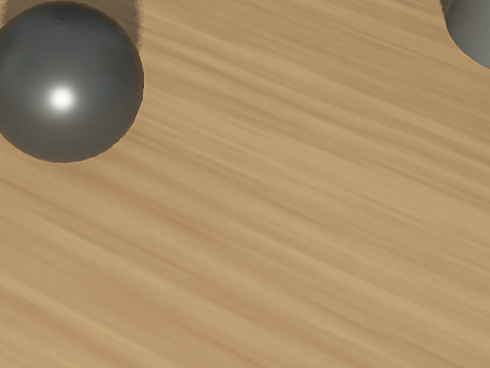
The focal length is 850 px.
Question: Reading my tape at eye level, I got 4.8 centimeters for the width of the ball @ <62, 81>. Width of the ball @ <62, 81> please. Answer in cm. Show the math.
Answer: Real span = 4.8 cm (your figure)
So the width is 4.8 cm.
